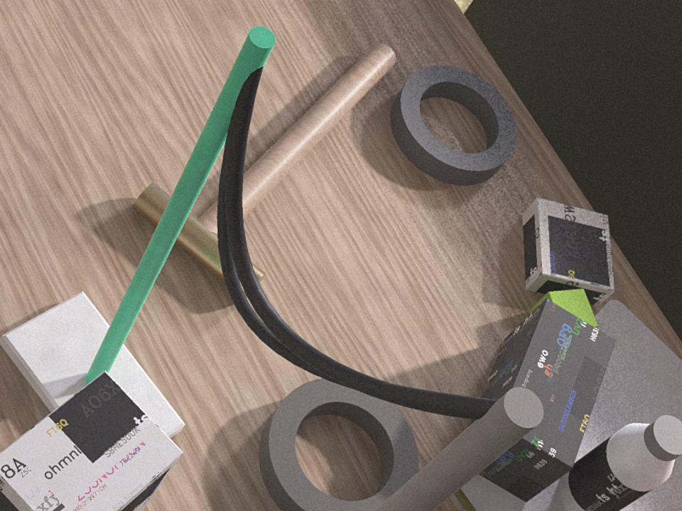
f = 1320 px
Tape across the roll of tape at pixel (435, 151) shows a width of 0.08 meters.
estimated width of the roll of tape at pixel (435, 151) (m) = 0.08
